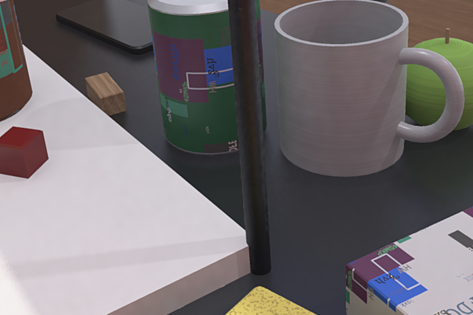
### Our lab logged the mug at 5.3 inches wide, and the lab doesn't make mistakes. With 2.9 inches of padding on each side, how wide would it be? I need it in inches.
11.1 inches.

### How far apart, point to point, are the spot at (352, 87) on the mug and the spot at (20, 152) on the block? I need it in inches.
10.2 inches.

